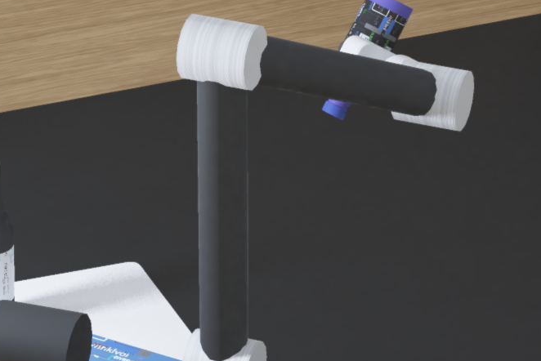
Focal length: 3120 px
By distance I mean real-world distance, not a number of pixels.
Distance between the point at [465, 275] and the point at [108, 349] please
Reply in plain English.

The vector from the point at [465, 275] to the point at [108, 349] has a length of 0.5 m.

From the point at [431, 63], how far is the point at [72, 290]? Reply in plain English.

In the real scene, the point at [431, 63] and the point at [72, 290] are separated by 0.9 m, point to point.

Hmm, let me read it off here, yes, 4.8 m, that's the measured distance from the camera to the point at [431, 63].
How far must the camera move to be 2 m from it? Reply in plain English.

It works out to 2.8 m.

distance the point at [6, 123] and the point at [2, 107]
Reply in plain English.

The segment joining the point at [6, 123] and the point at [2, 107] has a length of 1.8 m.

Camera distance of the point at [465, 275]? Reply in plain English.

The point at [465, 275] has a depth from the camera of 4.2 m.

